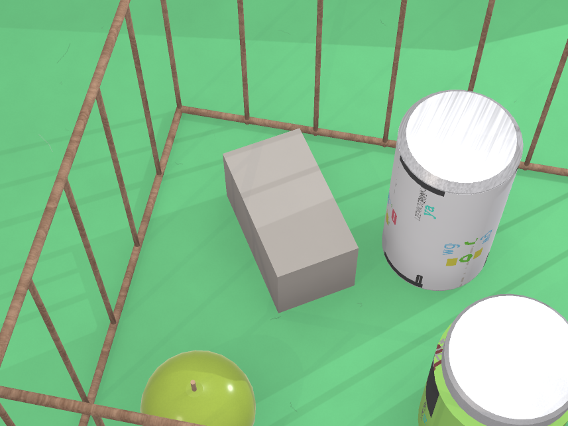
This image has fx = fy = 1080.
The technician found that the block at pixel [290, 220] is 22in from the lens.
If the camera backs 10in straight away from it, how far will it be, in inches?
32
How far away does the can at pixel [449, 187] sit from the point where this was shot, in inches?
19.4
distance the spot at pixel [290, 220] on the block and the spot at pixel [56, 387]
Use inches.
5.9
